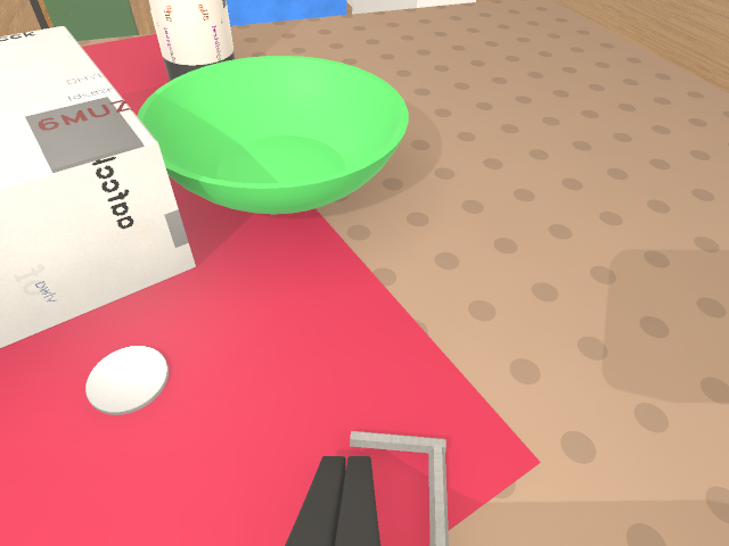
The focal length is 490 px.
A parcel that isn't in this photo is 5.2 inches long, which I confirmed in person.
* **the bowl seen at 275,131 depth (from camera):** 10 inches
